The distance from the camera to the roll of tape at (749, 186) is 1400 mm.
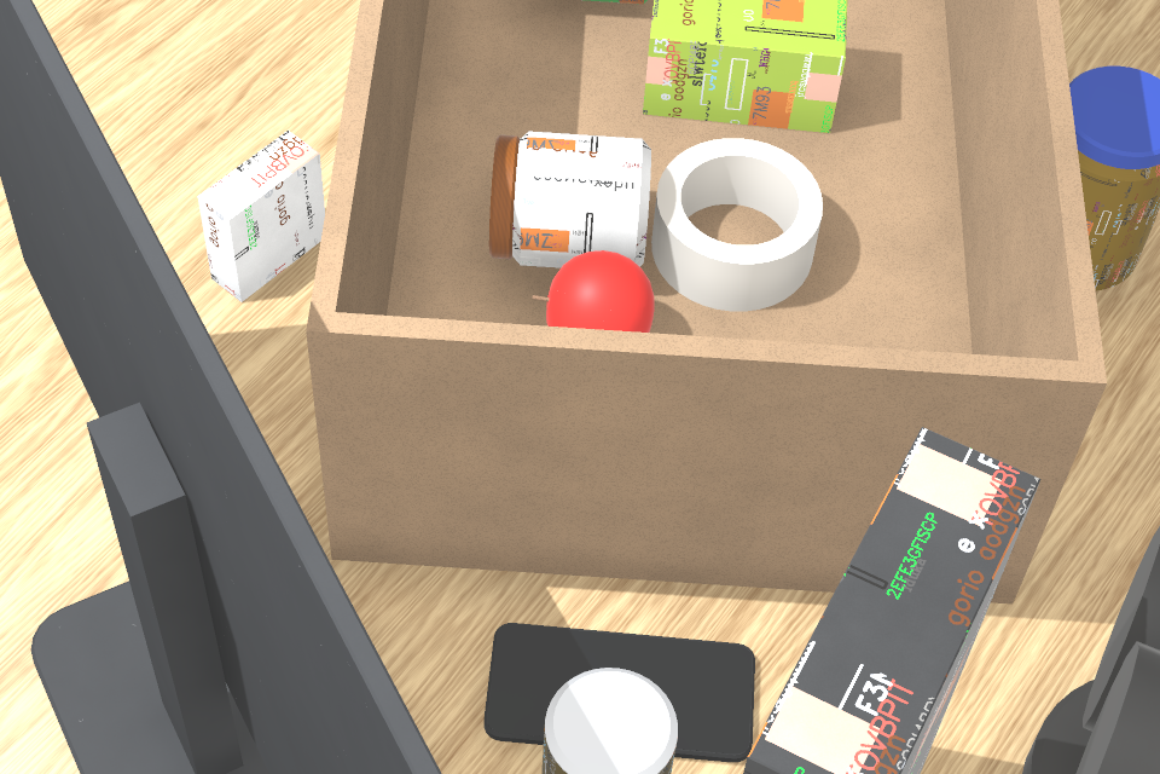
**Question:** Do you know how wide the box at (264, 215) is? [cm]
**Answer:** 9.4 centimeters.

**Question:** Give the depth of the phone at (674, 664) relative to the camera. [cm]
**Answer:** 119.7 centimeters.

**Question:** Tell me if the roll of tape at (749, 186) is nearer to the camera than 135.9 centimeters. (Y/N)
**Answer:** N.

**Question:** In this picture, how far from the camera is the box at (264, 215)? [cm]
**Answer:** 131.2 centimeters.

